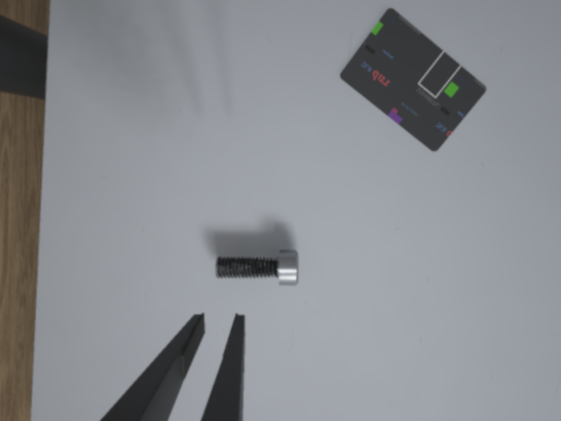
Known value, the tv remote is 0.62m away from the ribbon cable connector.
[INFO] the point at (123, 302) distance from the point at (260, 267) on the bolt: 0.114m
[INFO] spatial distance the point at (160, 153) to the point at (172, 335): 0.14m
